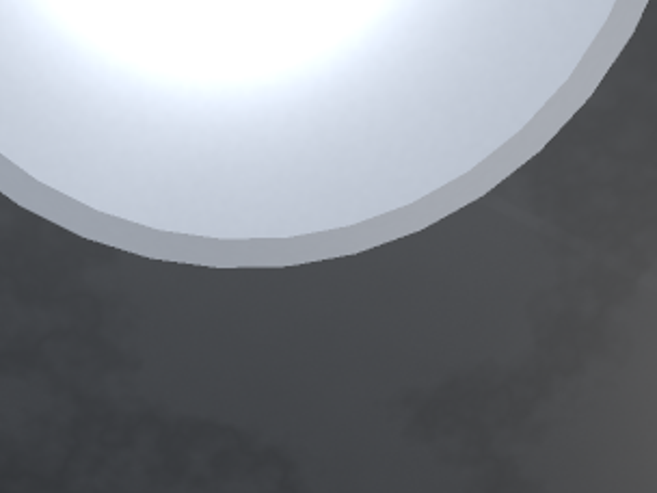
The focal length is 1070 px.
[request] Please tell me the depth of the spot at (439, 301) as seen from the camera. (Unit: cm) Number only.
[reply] 22.2
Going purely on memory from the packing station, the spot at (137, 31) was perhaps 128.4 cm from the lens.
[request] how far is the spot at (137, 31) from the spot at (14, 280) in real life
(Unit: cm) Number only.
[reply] 14.4
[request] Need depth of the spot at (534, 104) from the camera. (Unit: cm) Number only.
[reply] 8.2
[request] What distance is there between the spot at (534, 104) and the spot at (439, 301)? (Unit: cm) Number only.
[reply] 14.2
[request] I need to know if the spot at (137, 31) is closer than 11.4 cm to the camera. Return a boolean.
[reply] True
